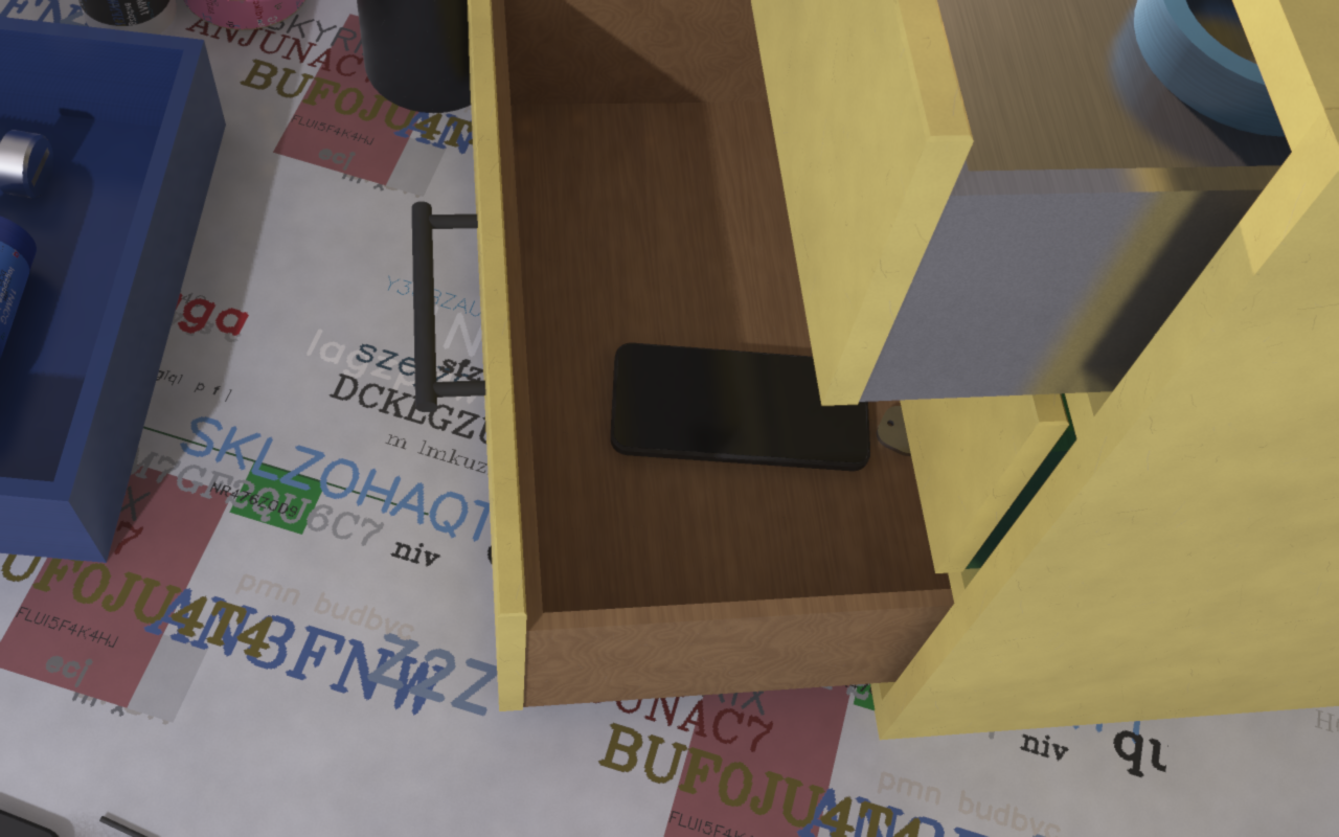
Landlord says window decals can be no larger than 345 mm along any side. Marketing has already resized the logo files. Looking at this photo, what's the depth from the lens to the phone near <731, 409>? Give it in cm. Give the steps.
Actual size ~ 14.6 cm
Edges: (612, 397), (868, 415)
Apparent size = sqrt((868 - 612)**2 + (415 - 397)**2) = 257 px
Focal length ~ 1420 px
Depth = focal length * actual size / apparent size = 1420 * 14.6 / 257 = 80.7 cm
